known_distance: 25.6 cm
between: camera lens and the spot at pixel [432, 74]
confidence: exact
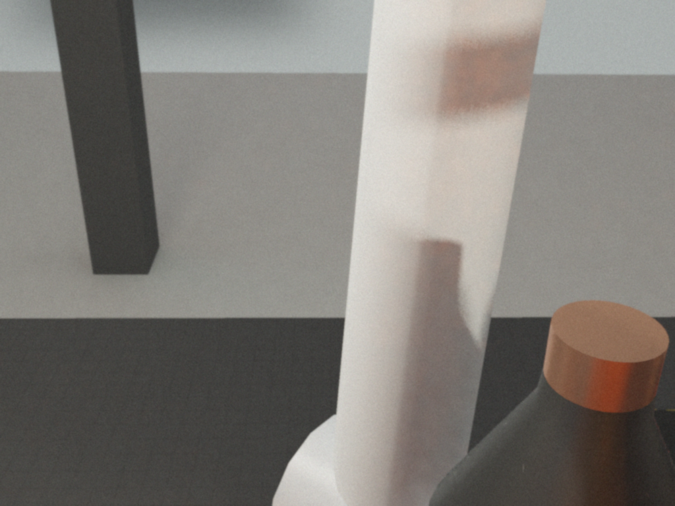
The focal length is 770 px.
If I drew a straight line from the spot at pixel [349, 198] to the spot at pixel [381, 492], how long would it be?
227.1 cm

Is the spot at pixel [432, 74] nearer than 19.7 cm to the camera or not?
nope

